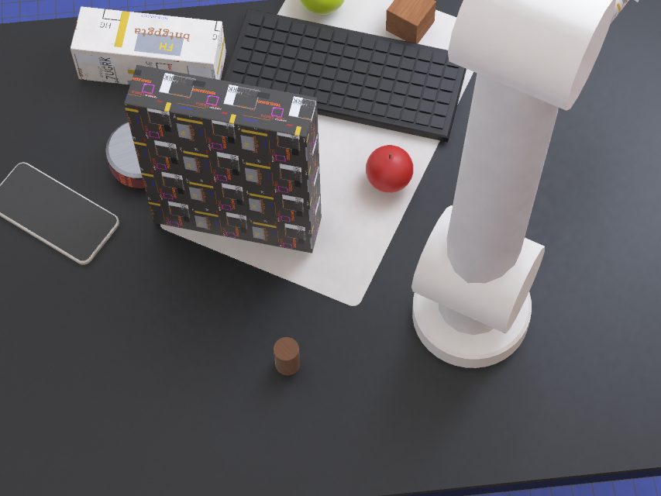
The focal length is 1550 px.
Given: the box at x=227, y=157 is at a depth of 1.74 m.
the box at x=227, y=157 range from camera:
1.74 m
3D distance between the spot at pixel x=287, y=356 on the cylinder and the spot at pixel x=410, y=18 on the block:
0.5 m
